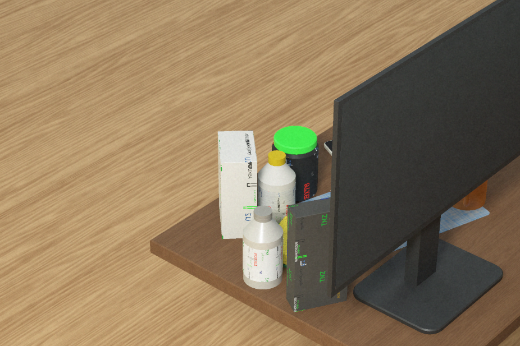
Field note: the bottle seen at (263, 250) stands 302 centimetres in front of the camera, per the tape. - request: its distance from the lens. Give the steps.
Depth ≈ 302.0 cm (as stated)
Answer: 302.0 cm
